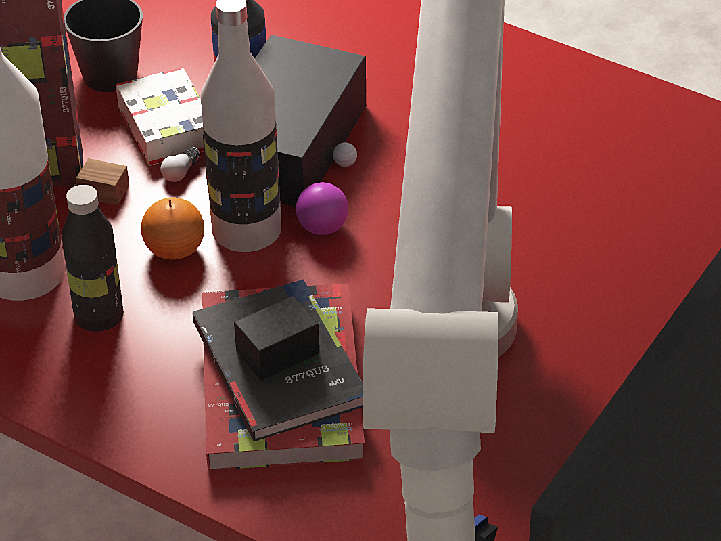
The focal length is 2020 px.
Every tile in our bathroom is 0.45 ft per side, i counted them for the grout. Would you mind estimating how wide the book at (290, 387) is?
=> That'd be about 0.4 ft.
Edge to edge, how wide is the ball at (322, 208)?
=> I'd say 0.2 ft.
